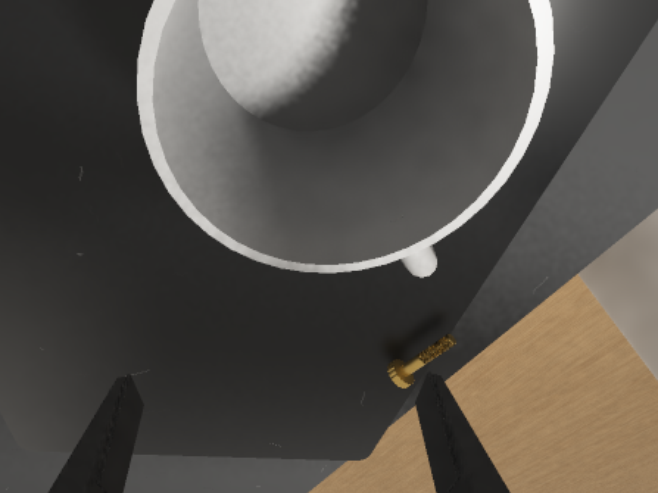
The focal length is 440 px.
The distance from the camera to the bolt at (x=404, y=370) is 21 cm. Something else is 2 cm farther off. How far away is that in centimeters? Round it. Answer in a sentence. Going by the figure you gave, it's 23 cm.
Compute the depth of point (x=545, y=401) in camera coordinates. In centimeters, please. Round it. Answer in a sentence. Measured from the camera, point (x=545, y=401) is 157 cm away.
